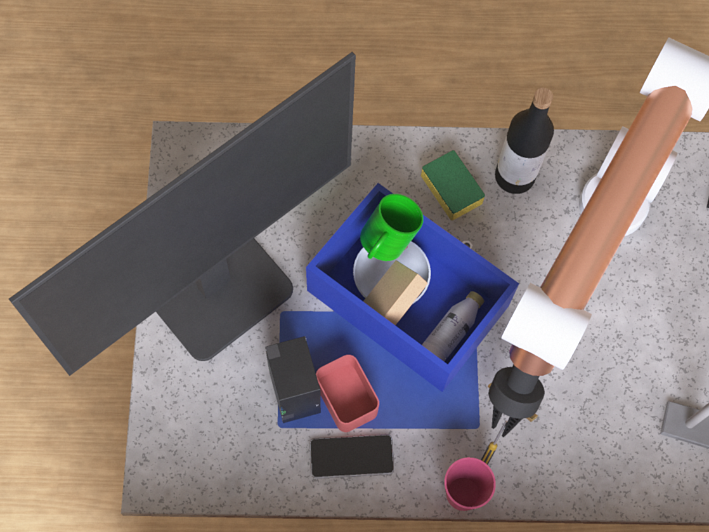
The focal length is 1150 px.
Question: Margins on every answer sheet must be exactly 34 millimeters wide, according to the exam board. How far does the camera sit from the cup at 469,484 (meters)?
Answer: 1.93 meters

